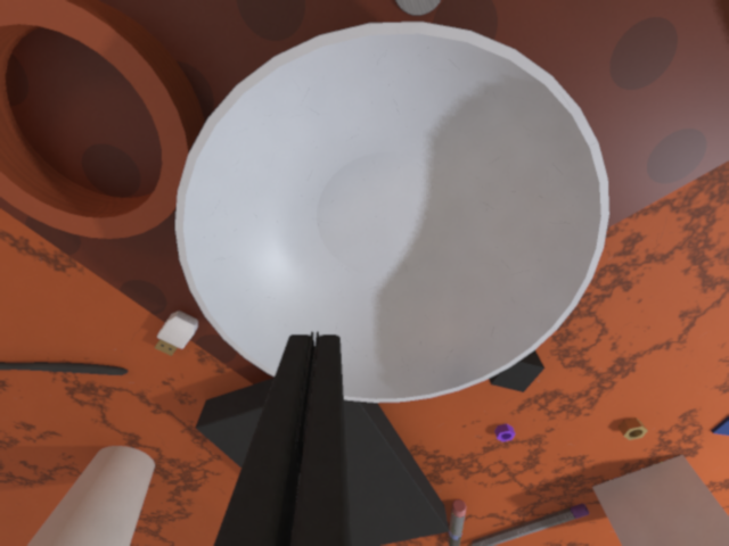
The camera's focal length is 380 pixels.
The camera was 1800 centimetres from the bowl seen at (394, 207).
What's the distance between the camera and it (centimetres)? About 19.9 centimetres, going by the photo. Is 1800 centimetres a typo?
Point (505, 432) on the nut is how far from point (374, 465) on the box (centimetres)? 10.8 centimetres
